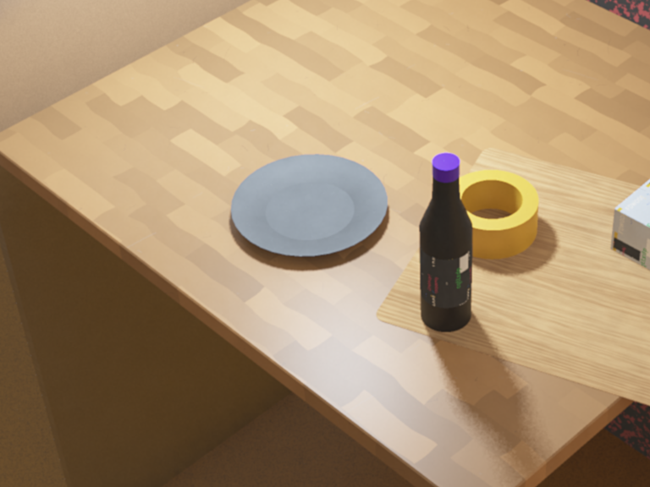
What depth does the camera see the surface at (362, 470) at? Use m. ~2.67 m
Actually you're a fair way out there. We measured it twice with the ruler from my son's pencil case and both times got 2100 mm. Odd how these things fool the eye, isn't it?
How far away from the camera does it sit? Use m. 2.1 m
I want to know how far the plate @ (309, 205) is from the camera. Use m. ~1.46 m
